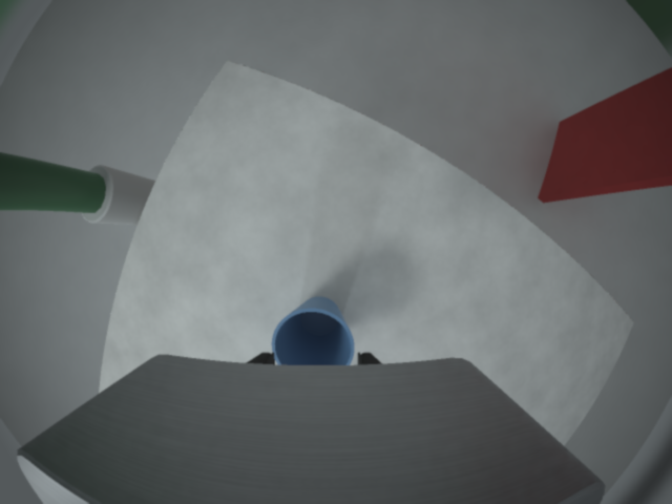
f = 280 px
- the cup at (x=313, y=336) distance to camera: 13 inches
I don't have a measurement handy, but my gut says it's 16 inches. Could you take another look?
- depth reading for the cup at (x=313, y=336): 13 inches
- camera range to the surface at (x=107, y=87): 45 inches
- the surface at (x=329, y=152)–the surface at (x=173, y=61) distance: 60 inches
